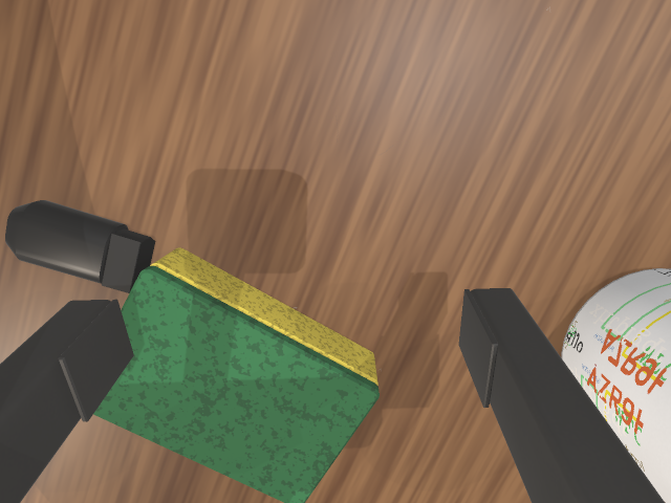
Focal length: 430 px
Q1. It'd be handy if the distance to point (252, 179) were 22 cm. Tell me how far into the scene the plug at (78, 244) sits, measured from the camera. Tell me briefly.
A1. Close to 15.9 cm.

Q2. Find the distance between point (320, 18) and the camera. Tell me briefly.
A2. 15.3 cm, roughly.

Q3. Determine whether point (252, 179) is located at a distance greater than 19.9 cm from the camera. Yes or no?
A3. No.

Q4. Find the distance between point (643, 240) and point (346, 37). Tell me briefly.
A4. They're about 14.5 cm apart.

